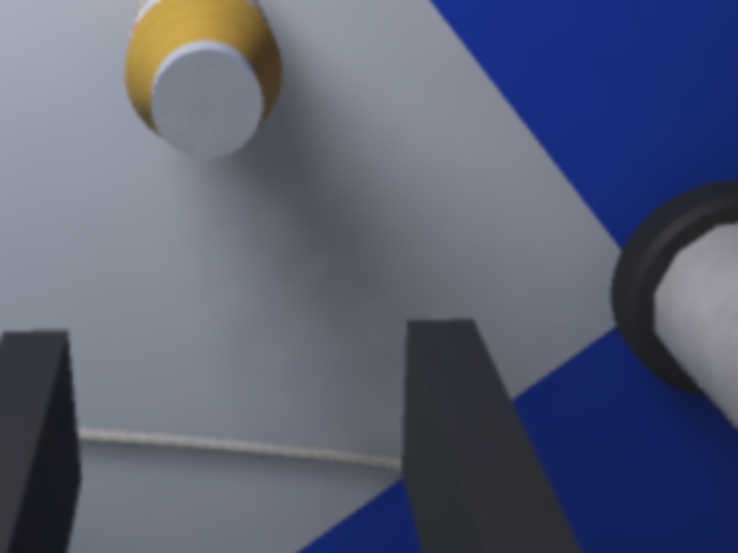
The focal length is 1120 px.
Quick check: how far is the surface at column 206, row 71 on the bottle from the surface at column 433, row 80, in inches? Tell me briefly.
Roughly 6.6 in in a straight line.
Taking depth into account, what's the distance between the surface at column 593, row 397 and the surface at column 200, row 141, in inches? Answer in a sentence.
I'd say 10.6 in.
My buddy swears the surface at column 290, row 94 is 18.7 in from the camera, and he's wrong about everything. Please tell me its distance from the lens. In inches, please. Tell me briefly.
Roughly 17.2 in from the viewpoint.
